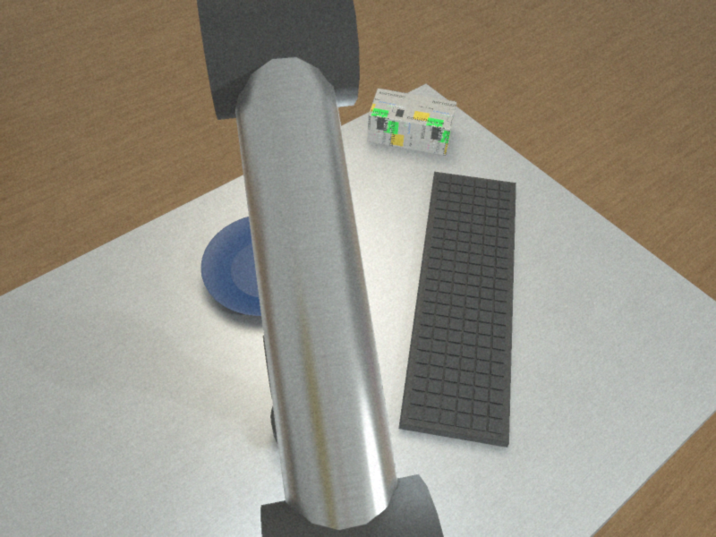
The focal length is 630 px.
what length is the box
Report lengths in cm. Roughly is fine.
roughly 13 centimeters
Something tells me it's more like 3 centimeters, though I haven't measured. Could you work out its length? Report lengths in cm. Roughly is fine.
roughly 13 centimeters
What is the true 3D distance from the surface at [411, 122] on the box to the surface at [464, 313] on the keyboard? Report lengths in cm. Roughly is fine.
roughly 34 centimeters
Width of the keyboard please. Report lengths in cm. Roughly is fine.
roughly 13 centimeters
